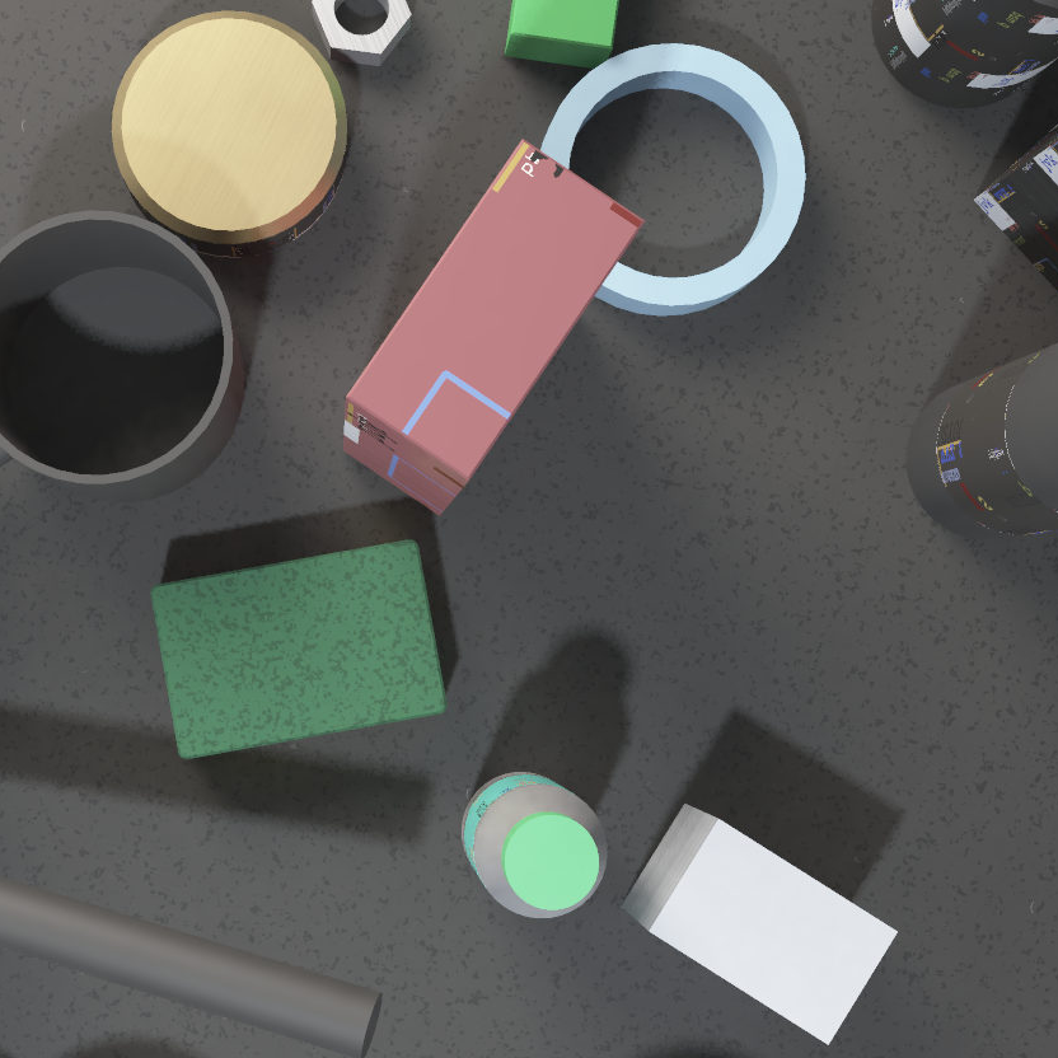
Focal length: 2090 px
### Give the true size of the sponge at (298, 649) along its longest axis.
Approx. 9.7 cm.

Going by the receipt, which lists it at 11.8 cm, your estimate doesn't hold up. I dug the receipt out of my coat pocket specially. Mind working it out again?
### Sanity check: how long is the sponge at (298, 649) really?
11.8 cm.

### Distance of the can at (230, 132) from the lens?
Approx. 91.6 cm.

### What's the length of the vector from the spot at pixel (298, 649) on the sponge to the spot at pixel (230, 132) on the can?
Approx. 22.8 cm.

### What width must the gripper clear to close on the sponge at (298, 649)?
Approx. 7.6 cm.

